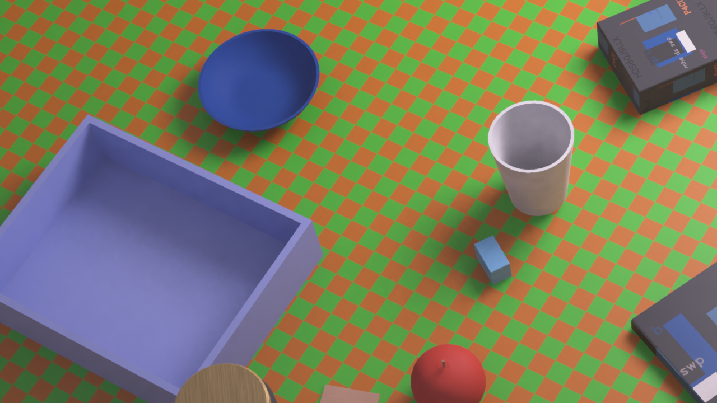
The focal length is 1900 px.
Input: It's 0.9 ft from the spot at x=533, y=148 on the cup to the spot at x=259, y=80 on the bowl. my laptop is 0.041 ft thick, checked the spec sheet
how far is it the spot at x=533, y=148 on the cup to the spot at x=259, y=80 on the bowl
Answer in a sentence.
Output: The stated value is 0.9 ft.
